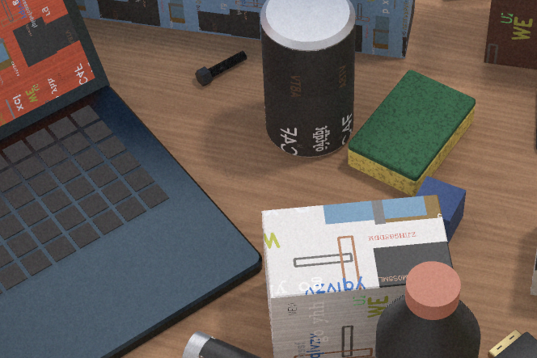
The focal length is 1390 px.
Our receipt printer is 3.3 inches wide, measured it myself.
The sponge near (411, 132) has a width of 2.5 inches.
